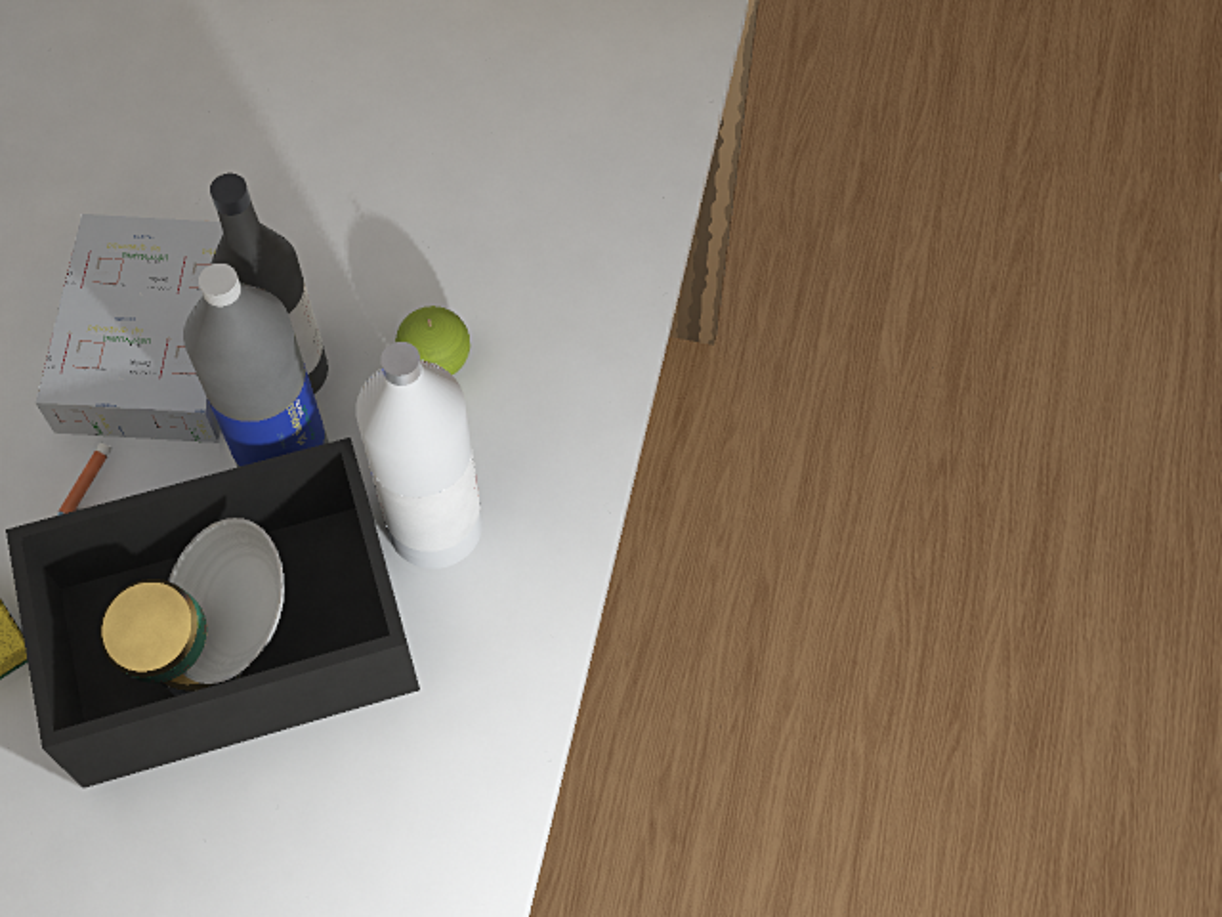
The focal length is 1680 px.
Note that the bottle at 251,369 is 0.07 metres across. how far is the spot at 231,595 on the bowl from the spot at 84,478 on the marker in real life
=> 0.18 metres.
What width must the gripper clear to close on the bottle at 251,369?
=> 0.07 metres.
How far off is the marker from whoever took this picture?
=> 1.31 metres.
